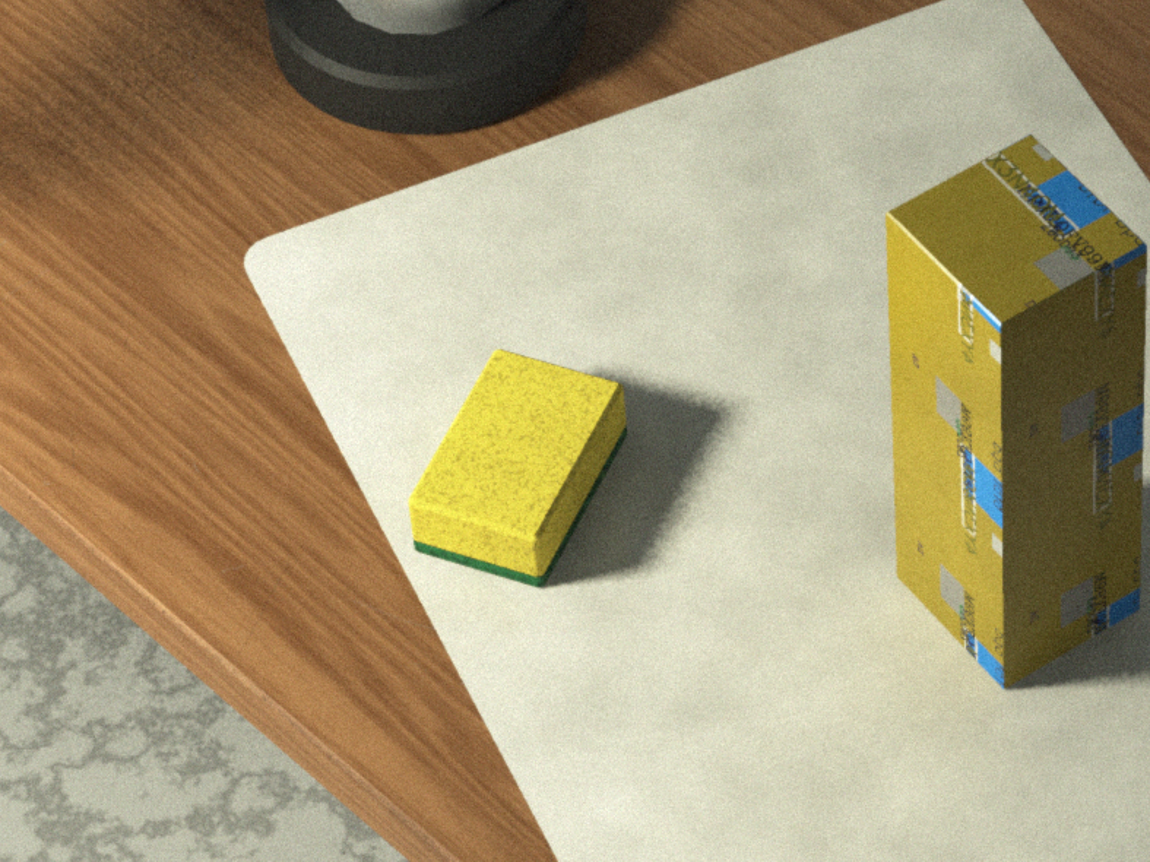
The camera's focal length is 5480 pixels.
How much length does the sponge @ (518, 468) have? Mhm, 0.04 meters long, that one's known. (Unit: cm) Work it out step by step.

Actual size = 4.0 cm (as stated)
No estimate is needed, so the answer is 4.0 cm.
